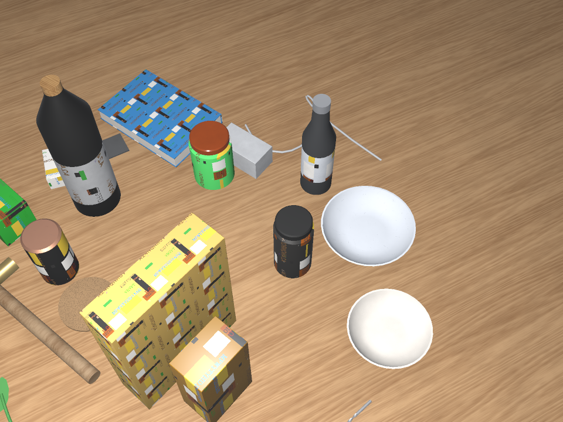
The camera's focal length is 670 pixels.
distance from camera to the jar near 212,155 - 118.5 centimeters
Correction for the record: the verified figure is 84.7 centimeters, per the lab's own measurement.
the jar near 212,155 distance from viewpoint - 84.7 centimeters
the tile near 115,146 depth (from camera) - 95.1 centimeters
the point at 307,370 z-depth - 77.4 centimeters
